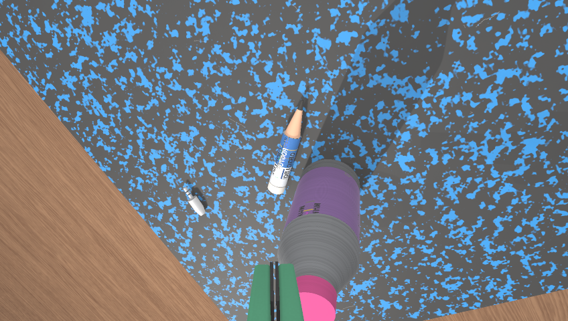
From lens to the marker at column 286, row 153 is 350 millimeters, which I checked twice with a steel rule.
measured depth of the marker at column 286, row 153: 350 millimeters
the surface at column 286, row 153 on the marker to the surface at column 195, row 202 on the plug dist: 137 millimeters
